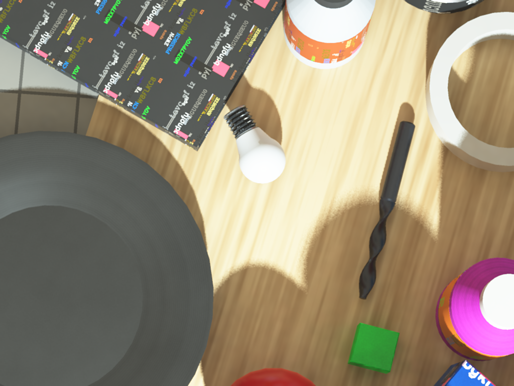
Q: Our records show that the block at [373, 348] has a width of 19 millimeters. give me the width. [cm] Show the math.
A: True span: about 1.9 cm (from the question)
No estimate is needed, so the answer is 1.9 cm.
